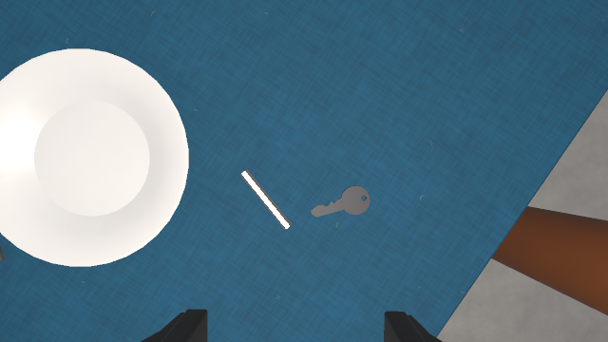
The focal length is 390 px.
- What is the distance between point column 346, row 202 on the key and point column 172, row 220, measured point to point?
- Approximately 12.9 cm
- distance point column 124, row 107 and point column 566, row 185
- Approximately 109.6 cm
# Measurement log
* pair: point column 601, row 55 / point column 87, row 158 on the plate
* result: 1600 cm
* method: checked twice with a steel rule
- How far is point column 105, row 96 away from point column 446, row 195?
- Approximately 26 cm
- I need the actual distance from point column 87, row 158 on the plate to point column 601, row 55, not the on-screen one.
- I think there's been a mix-up: it looks like 38.6 cm, not 1600 cm.
